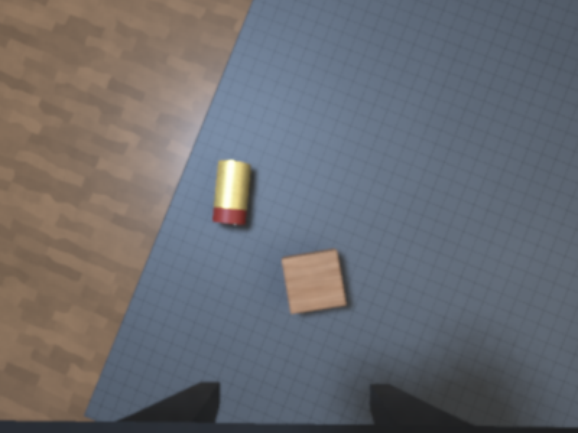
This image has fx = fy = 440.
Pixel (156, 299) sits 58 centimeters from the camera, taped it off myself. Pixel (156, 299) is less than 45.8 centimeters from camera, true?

no

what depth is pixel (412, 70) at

56.8 centimeters

